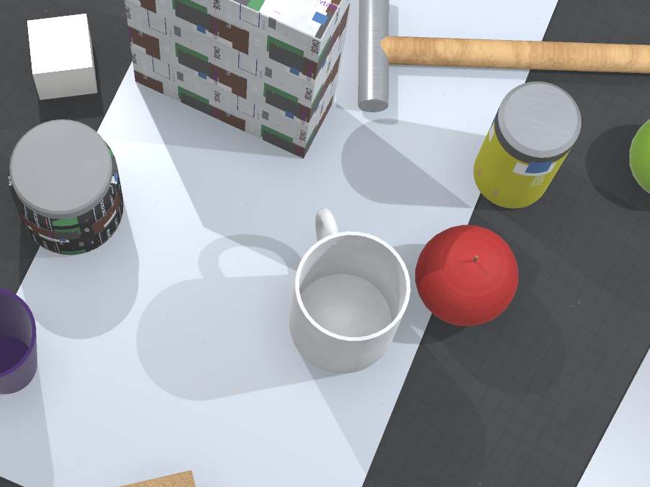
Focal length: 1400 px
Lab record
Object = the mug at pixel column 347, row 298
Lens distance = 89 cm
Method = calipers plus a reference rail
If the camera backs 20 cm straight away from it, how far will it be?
Going by the figure you gave, it's 109 cm.
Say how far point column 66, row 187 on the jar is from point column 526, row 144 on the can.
It comes to 27.5 cm.
